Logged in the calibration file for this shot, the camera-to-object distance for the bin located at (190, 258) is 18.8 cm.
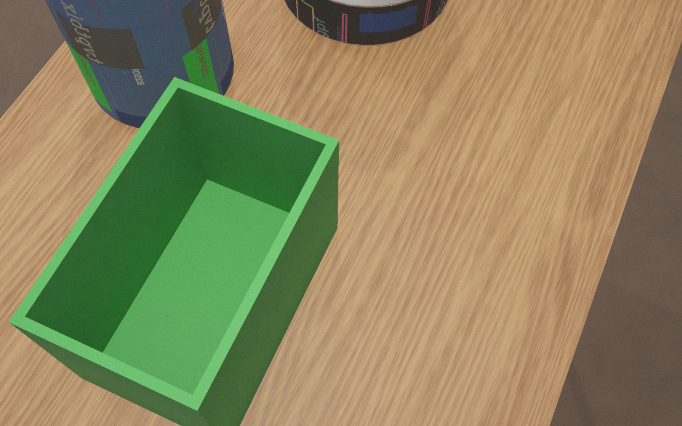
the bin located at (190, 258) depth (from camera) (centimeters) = 18.8
